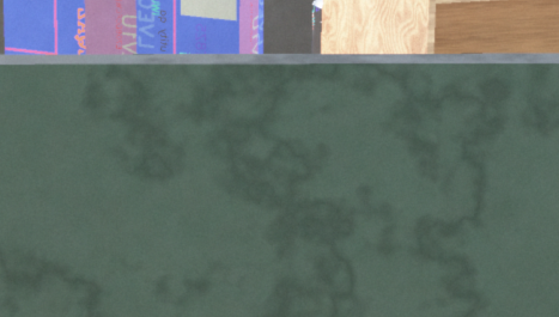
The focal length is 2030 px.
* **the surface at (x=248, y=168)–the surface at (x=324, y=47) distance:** 87.5 cm.
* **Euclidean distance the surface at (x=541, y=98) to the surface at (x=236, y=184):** 16.6 cm.
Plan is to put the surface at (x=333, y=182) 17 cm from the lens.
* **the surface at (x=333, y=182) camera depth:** 106.8 cm.
